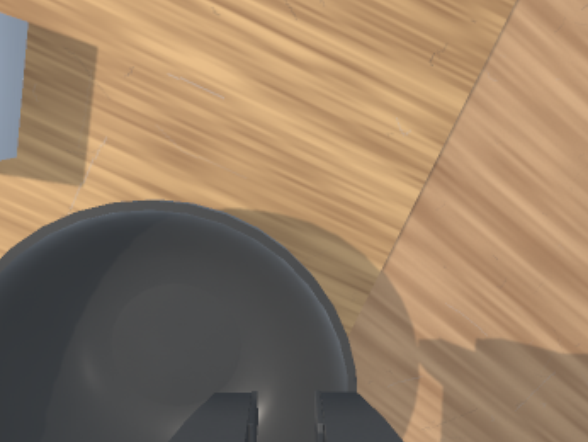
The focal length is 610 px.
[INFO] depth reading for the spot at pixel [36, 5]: 22.1 centimetres
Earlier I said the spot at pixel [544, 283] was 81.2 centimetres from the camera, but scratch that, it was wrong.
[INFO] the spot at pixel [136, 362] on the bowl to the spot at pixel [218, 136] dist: 9.6 centimetres
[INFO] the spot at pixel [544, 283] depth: 25.1 centimetres
